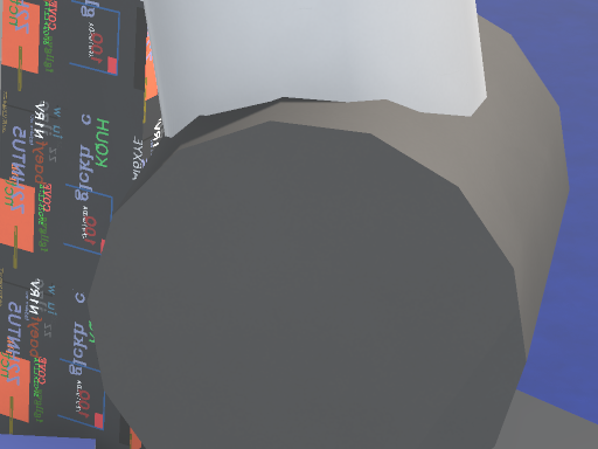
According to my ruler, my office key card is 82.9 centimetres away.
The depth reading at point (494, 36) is 66.9 centimetres.
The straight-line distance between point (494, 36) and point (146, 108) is 20.1 centimetres.
